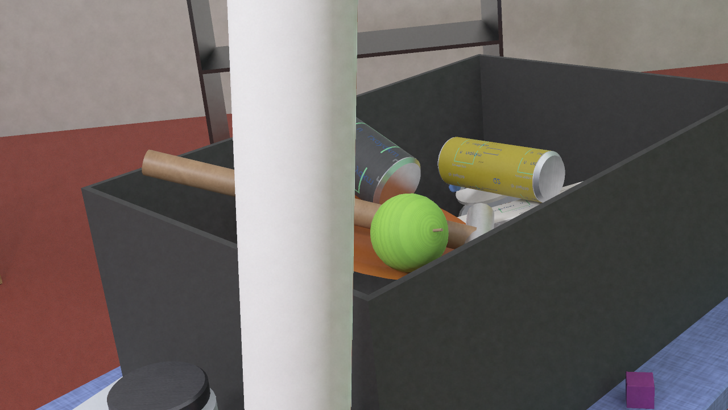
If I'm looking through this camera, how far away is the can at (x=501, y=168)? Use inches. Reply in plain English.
37.1 in from the camera.
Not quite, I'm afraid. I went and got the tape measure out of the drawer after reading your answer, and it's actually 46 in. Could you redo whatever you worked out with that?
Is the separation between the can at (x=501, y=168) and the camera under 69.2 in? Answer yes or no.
Yes
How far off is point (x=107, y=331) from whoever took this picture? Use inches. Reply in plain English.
The depth is 117 in.
